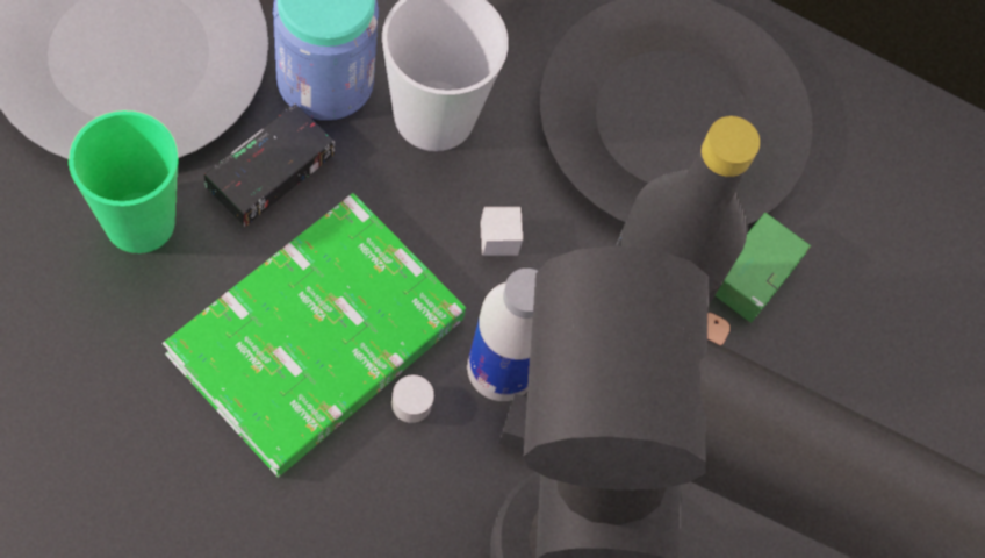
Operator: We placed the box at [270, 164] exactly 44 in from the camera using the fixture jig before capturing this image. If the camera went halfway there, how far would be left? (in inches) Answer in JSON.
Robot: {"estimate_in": 22}
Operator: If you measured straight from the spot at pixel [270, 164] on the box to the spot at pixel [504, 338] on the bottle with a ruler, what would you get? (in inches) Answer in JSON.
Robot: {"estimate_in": 9.7}
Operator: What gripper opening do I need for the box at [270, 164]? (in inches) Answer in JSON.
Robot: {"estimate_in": 1.8}
